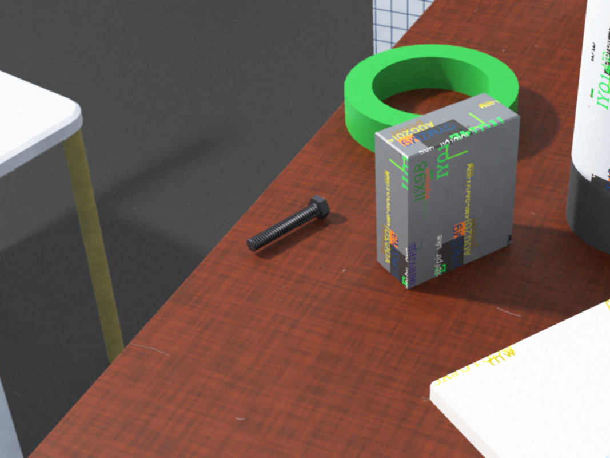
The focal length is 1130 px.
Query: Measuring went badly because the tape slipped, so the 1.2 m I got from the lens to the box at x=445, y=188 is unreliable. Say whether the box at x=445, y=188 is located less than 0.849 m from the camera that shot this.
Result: Yes
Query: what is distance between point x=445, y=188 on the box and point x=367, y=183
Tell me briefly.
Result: Straight line: 0.113 m.
